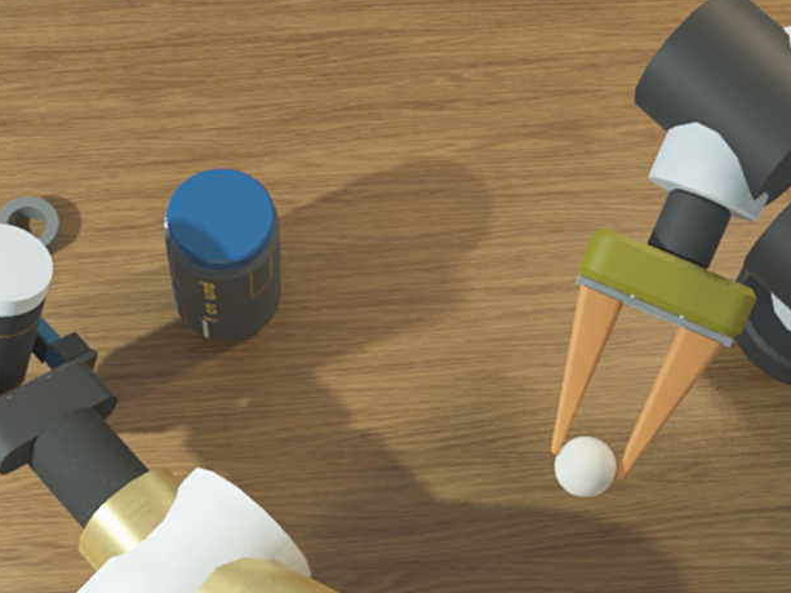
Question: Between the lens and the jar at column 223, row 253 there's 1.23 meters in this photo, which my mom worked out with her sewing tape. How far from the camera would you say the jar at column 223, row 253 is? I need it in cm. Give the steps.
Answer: Distance = 123.0 cm (from the question)
So the depth is 123.0 cm.
